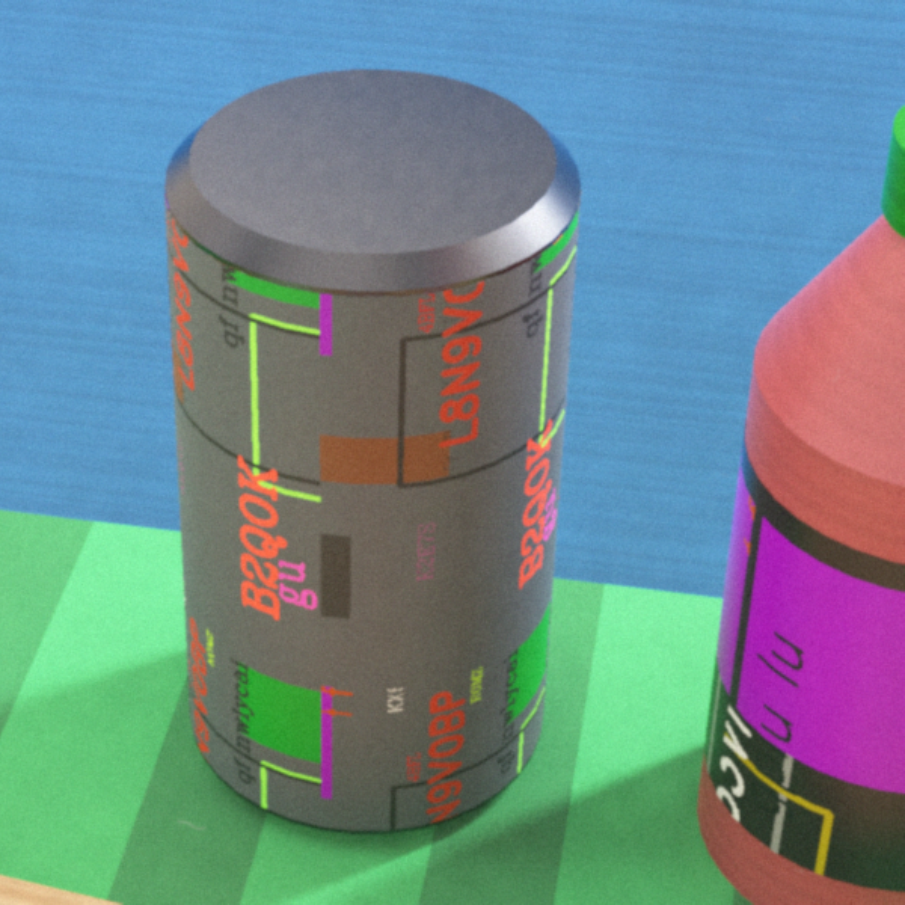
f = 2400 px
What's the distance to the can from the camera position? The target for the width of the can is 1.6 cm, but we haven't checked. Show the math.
True size ≈ 6.4 cm
Opposite edges: (177, 451), (561, 451)
Apparent size = 561 - 177 = 384 px
Depth = focal length · true size / apparent size = 2400 · 6.4 / 384 = 40.0 cm
